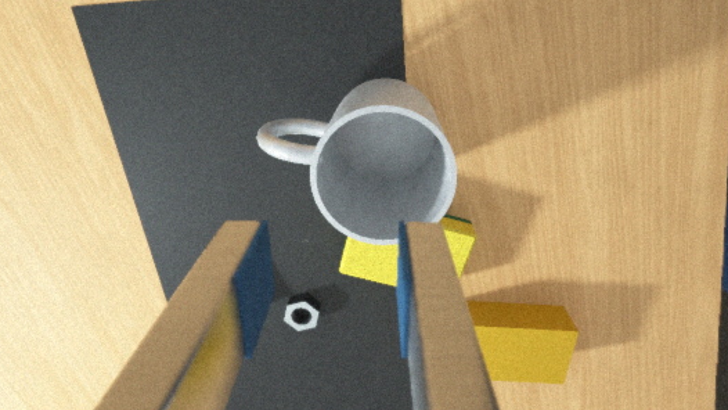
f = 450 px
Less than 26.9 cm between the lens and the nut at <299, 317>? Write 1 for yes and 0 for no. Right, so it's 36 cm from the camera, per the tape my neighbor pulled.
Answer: 0
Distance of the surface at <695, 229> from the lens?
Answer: ~31.9 cm
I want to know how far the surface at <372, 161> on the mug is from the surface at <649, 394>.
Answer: ~32.1 cm
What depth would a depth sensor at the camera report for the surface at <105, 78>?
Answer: ~30.1 cm
